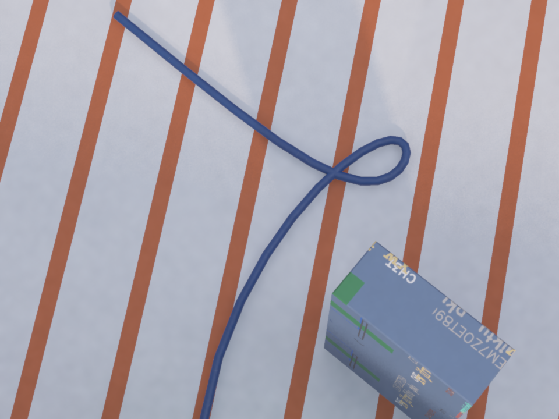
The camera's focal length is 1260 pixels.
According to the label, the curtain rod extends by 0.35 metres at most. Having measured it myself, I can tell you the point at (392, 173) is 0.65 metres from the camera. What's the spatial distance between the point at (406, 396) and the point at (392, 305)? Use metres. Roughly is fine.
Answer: approximately 0.09 metres
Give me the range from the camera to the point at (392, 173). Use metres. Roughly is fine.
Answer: 0.65 metres
